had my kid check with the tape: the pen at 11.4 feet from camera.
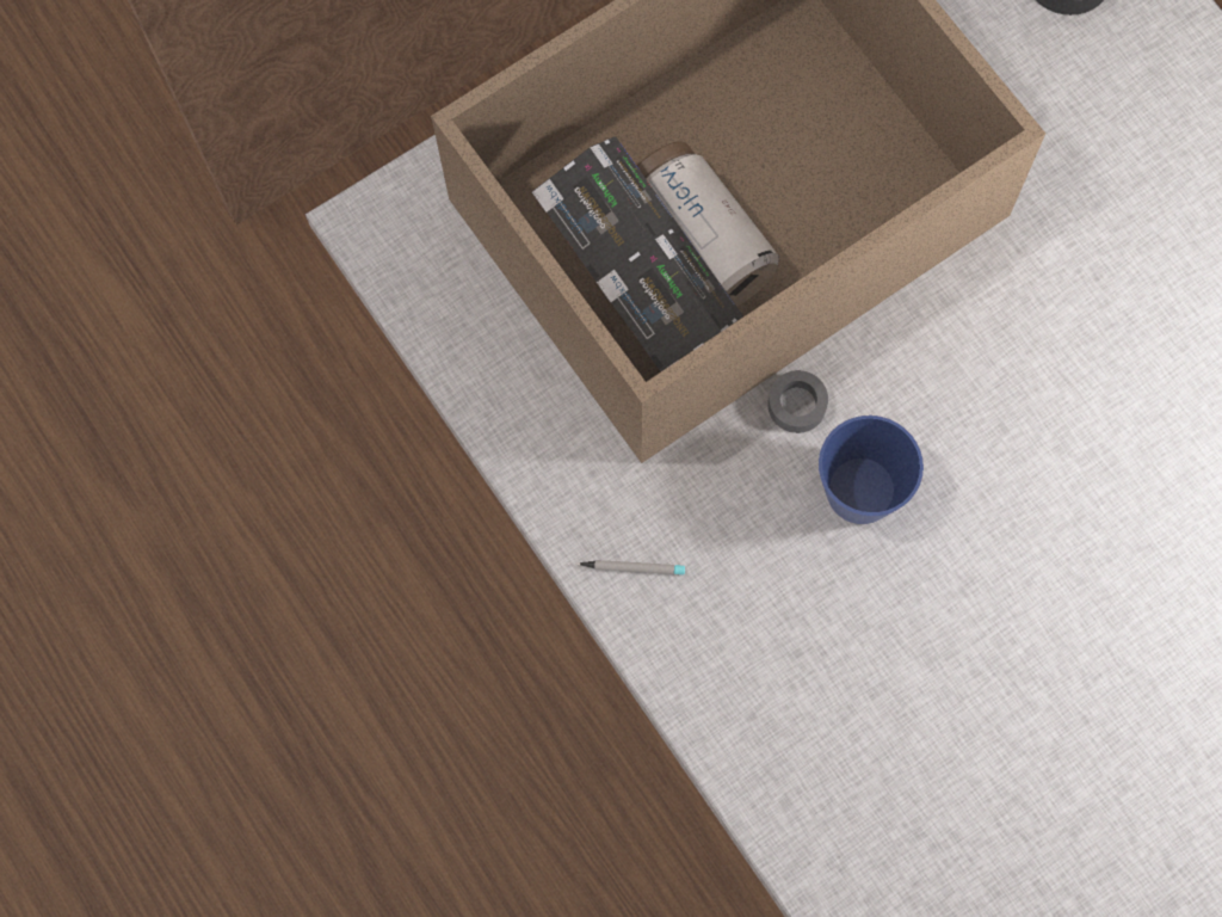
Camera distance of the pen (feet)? Seen from the camera, the pen lies at a depth of 11.4 feet.
